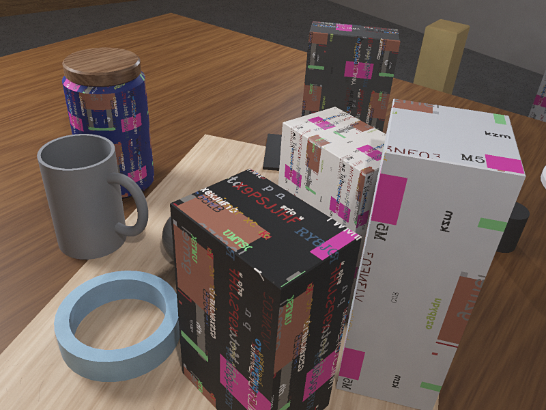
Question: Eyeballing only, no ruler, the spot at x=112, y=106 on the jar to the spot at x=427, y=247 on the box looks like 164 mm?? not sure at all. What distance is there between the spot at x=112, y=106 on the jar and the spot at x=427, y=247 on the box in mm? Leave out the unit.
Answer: 354

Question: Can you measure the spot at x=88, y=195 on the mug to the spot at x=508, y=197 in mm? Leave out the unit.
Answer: 347

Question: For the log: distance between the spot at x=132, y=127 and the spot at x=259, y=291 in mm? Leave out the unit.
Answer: 333

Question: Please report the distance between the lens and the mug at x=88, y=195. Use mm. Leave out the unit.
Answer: 462

